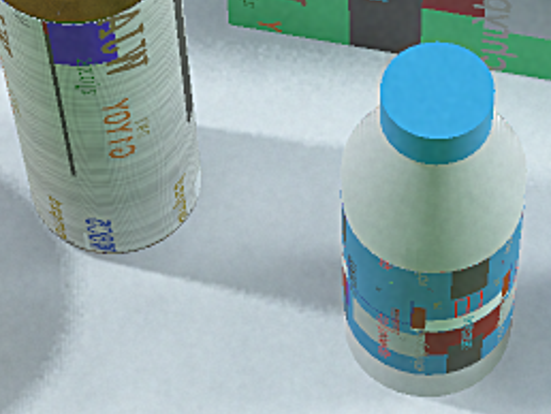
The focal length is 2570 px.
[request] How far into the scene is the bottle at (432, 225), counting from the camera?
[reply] Approximately 68.6 cm
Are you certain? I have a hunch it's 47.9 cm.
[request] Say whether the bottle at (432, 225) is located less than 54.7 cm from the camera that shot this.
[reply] No
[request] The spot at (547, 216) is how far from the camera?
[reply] Approximately 79.9 cm
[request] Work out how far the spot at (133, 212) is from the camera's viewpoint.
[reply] Approximately 77.3 cm
